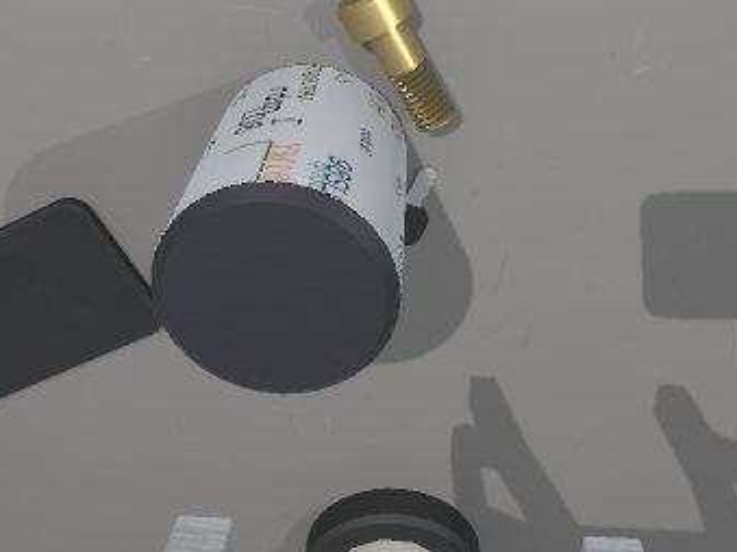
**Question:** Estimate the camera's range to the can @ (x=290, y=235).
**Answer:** ~26 cm

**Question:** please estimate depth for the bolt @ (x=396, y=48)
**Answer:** ~32 cm

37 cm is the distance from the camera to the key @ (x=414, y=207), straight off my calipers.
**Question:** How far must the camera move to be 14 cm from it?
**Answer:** 23 cm

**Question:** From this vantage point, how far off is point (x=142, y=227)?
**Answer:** ~38 cm

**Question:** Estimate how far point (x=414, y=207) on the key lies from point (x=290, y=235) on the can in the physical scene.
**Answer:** ~12 cm

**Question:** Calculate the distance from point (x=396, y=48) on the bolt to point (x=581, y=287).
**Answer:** ~14 cm

